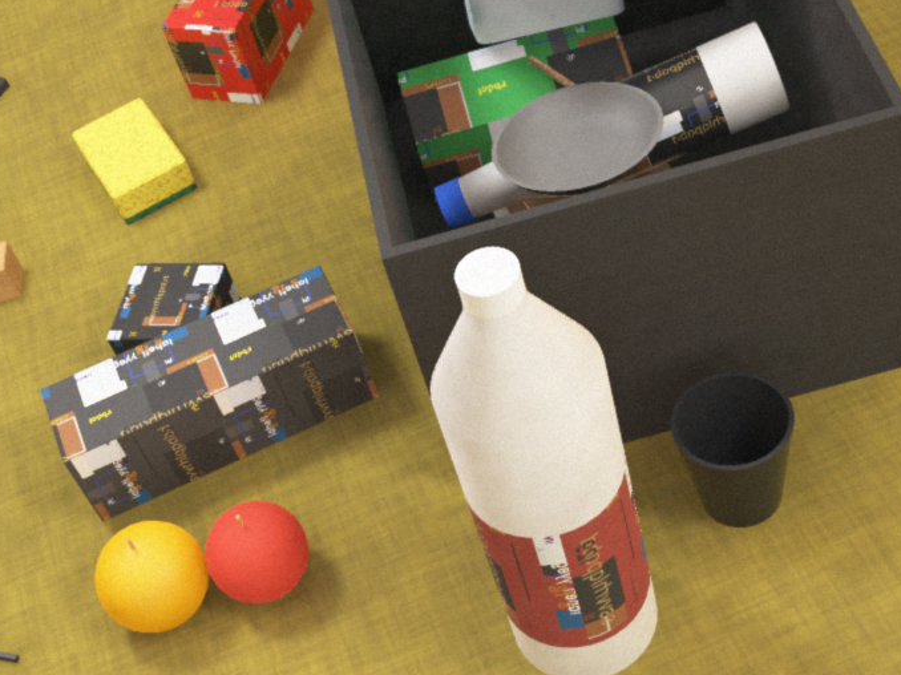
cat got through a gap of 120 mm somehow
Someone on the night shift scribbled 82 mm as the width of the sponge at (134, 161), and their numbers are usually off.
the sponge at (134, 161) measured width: 65 mm
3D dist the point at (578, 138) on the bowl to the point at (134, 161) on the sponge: 422 mm
